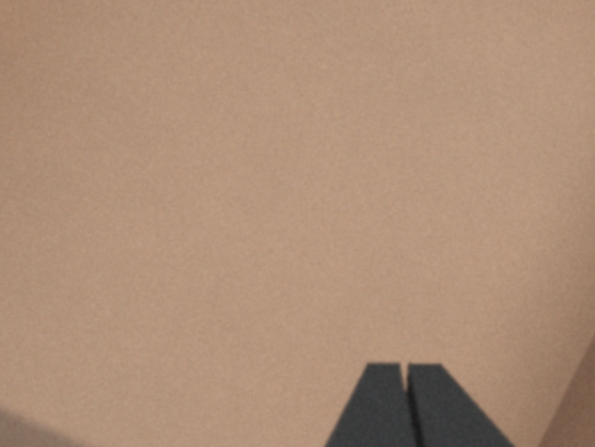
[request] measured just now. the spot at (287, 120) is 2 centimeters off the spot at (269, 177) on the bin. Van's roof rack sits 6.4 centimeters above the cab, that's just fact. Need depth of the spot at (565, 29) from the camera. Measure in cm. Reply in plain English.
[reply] The spot at (565, 29) has a depth from the camera of 29 centimeters.
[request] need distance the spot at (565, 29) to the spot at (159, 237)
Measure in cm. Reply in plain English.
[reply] Measured point to point, the spot at (565, 29) and the spot at (159, 237) are 16 centimeters apart.
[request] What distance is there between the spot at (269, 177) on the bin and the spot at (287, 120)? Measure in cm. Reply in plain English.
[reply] The vector from the spot at (269, 177) on the bin to the spot at (287, 120) has a length of 2 centimeters.
